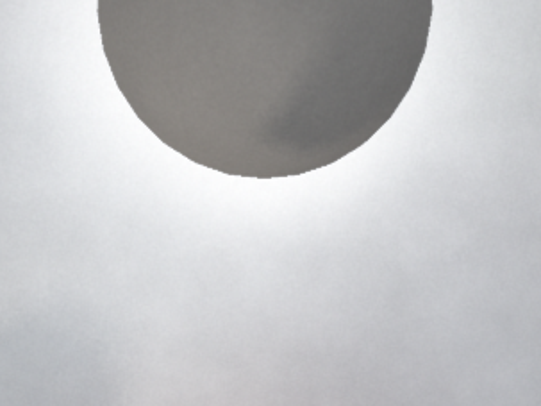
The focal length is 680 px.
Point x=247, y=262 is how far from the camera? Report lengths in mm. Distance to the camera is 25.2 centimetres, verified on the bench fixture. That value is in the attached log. 252 mm
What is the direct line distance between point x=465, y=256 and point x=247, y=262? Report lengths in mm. approx. 81 mm
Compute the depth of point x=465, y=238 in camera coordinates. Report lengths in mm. approx. 253 mm
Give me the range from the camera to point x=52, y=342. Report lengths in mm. approx. 256 mm
